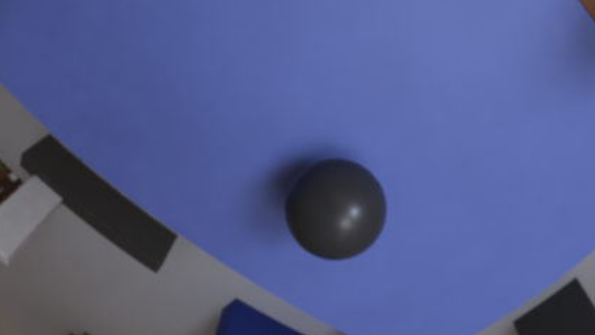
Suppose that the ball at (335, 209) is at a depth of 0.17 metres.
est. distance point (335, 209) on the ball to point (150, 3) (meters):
0.168
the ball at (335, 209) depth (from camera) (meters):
0.17
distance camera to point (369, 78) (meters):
0.192
